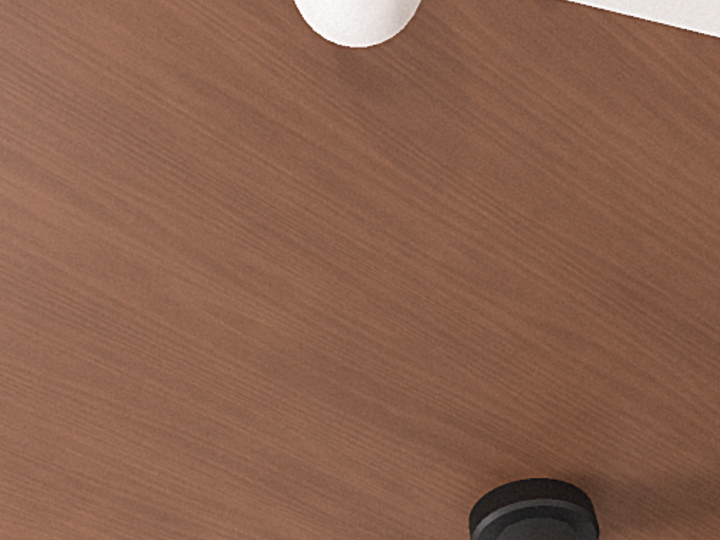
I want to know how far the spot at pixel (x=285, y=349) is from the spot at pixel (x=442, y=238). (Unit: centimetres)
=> Approximately 12 centimetres
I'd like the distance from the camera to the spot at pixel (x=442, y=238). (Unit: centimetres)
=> Approximately 44.2 centimetres
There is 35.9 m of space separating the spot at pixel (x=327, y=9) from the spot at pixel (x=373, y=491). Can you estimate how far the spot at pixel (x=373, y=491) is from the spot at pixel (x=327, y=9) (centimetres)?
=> Roughly 35.9 centimetres. The 35.9 m figure must have the wrong number or unit.
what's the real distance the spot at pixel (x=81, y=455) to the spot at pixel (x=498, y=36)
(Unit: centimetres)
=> Approximately 37.9 centimetres
